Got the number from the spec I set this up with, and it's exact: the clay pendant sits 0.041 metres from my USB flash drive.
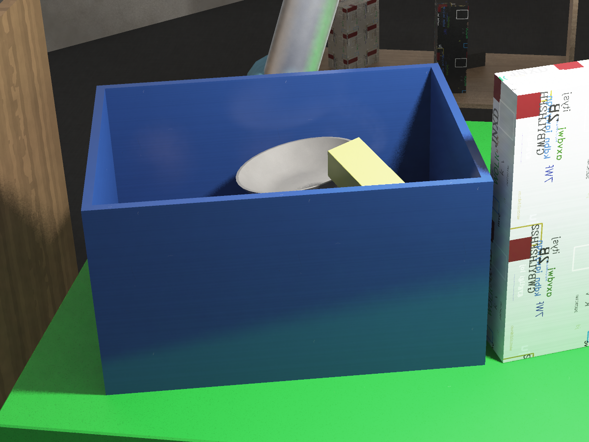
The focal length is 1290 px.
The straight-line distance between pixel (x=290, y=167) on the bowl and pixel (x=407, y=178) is 0.16 metres.
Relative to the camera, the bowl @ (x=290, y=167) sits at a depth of 1.5 metres.
